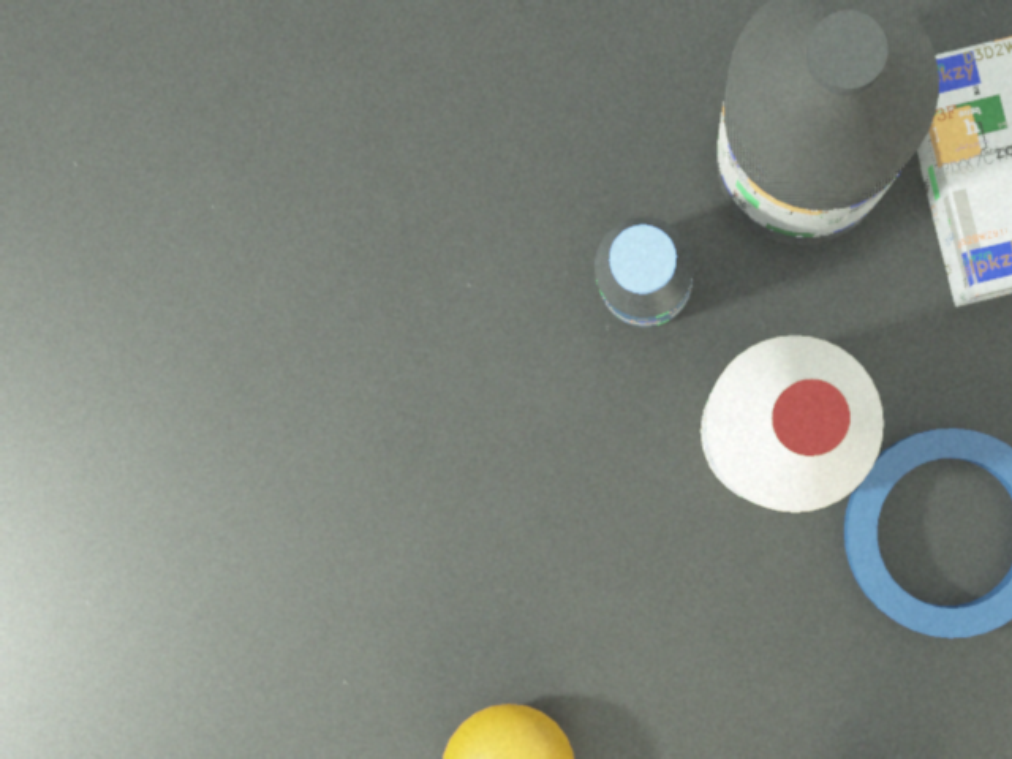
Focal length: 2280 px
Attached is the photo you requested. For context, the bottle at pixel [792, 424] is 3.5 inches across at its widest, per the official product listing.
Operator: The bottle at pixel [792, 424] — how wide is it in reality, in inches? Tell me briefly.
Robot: From what you told me, 3.5 inches.
